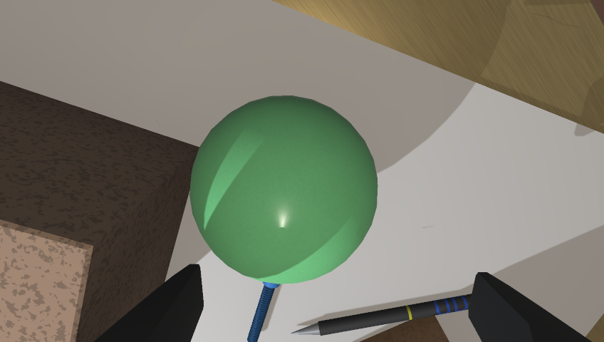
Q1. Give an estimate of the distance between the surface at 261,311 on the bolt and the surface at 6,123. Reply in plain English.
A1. The straight-line distance between the surface at 261,311 on the bolt and the surface at 6,123 is 0.131 meters.

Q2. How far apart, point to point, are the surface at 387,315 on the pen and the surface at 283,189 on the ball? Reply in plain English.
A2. In the real scene, the surface at 387,315 on the pen and the surface at 283,189 on the ball are separated by 0.123 meters, point to point.

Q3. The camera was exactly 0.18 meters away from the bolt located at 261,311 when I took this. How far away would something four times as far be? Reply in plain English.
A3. That comes to 0.72 meters.

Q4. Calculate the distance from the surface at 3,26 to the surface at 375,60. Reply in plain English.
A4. Taking depth into account, the surface at 3,26 and the surface at 375,60 are 0.162 meters apart.

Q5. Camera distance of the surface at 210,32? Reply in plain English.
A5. The distance between the lens and the surface at 210,32 is 0.142 meters.

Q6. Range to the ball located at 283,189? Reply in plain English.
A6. Relative to the camera, the ball located at 283,189 sits at a depth of 0.093 meters.

